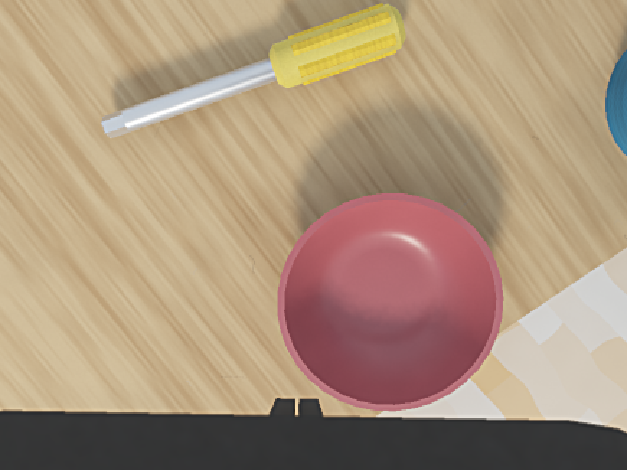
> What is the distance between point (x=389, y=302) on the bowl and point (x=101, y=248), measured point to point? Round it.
approx. 14 centimeters
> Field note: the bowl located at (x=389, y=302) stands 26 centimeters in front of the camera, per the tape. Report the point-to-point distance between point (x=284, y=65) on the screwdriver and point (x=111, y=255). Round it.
approx. 11 centimeters
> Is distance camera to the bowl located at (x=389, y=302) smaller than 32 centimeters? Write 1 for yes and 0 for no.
1
